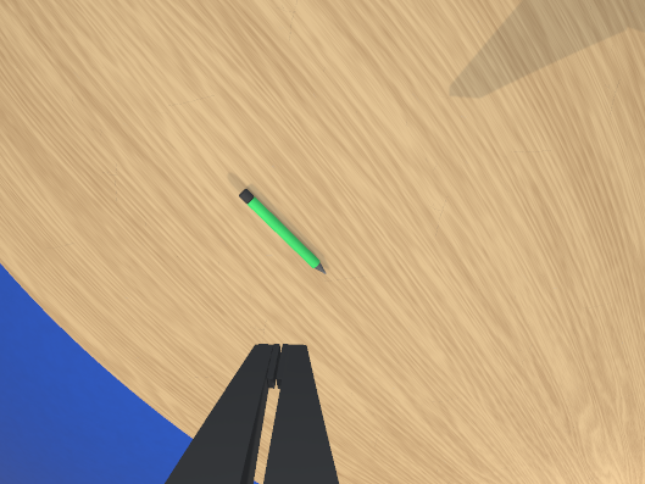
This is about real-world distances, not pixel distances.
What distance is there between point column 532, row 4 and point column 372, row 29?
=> About 11.7 centimeters apart.
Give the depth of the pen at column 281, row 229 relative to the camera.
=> About 29.3 centimeters from the camera.
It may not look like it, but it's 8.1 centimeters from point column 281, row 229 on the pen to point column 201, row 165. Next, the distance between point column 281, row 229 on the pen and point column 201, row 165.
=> I get 8.1 centimeters.
